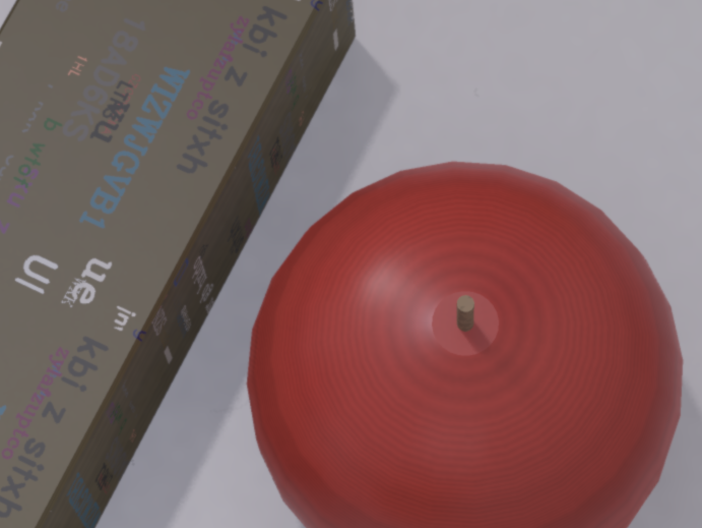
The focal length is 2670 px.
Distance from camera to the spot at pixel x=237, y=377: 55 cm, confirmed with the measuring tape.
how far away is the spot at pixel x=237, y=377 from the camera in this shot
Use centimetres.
55 cm.

